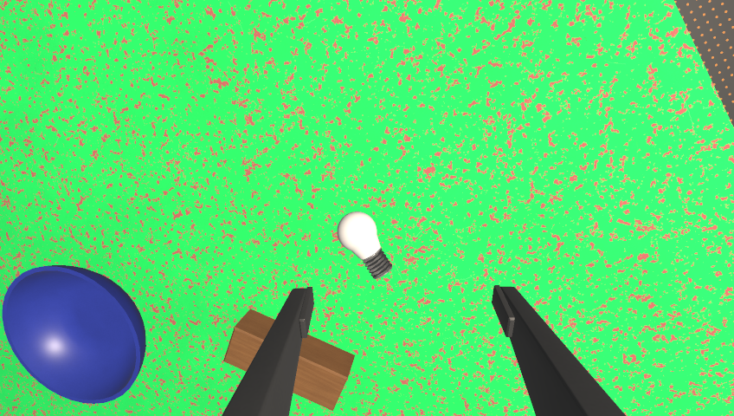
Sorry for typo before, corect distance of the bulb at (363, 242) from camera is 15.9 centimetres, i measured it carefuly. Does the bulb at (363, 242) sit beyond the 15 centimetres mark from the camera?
Yes.

